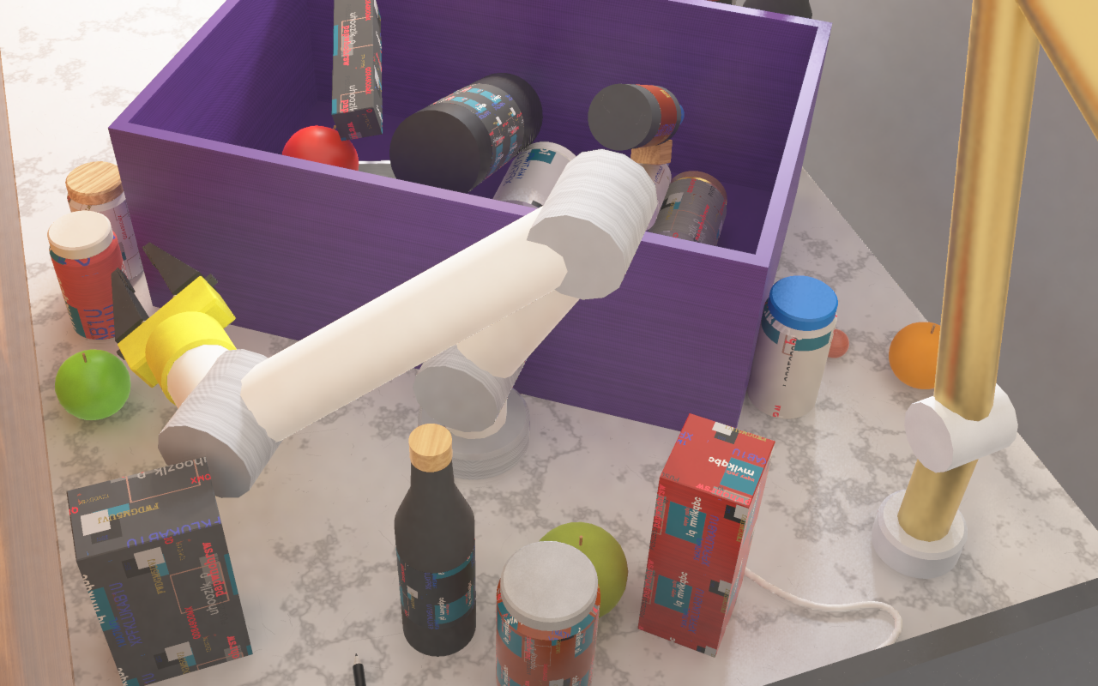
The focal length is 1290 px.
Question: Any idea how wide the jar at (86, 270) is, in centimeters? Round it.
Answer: 6 cm

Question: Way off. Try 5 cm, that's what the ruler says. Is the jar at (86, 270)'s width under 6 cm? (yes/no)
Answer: yes

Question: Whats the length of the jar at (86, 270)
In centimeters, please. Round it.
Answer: 11 cm

